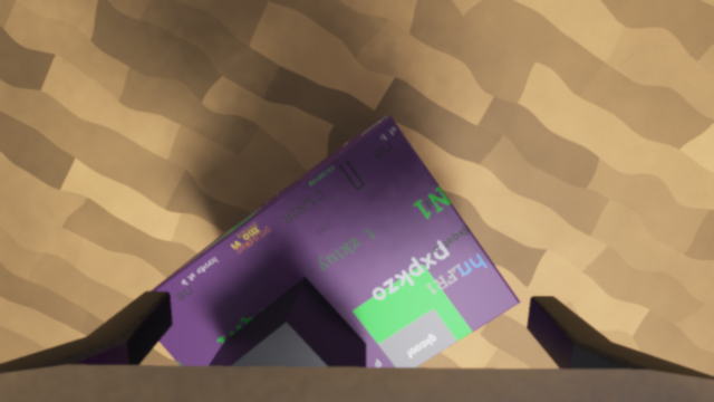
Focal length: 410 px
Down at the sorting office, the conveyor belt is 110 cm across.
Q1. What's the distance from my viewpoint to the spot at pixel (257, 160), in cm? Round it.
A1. 22 cm

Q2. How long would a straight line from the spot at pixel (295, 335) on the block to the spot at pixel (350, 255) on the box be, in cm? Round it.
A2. 4 cm

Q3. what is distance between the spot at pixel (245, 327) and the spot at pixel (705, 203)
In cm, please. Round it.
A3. 24 cm

